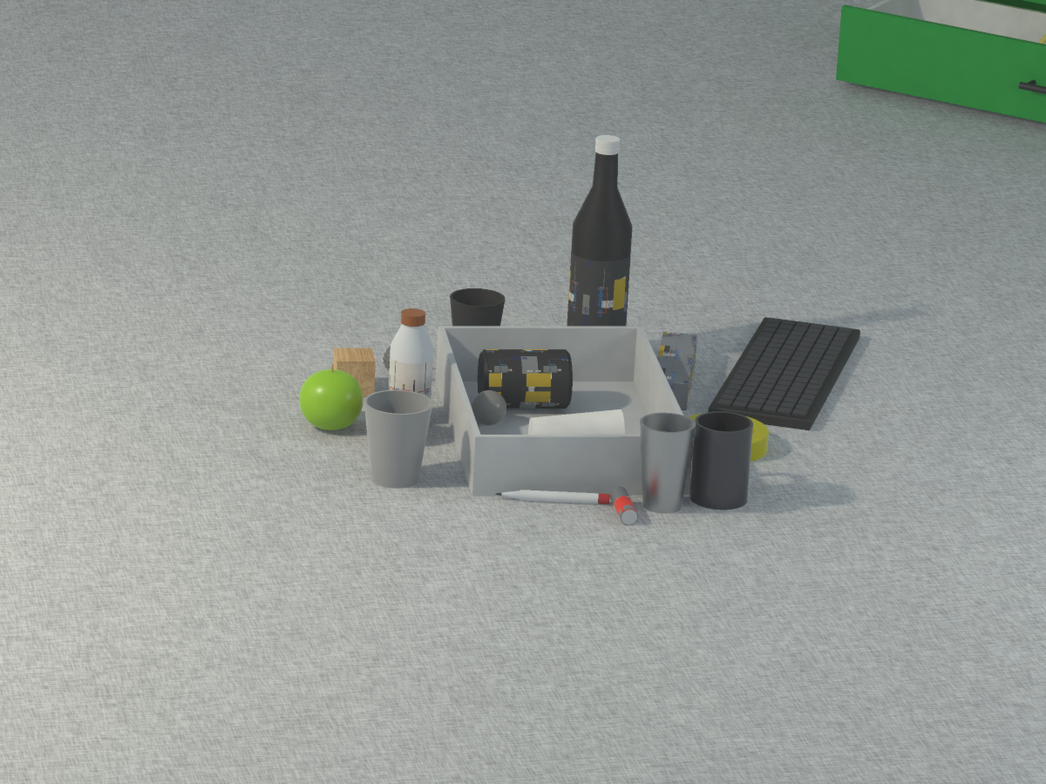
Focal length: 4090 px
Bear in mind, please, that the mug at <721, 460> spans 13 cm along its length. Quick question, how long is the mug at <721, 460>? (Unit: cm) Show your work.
Physical size ≈ 13.0 cm (your figure)
Answer: 13.0 cm
